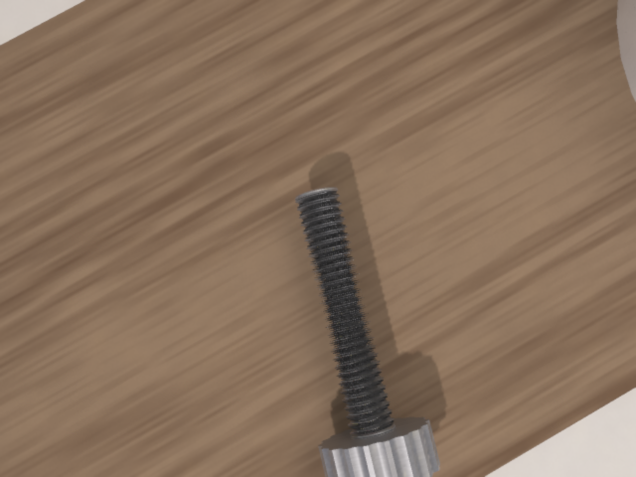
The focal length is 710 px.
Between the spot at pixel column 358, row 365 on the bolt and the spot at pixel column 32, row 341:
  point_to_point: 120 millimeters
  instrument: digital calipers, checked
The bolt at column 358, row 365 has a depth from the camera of 235 millimeters.
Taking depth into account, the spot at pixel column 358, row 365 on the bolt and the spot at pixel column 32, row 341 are 120 millimeters apart.
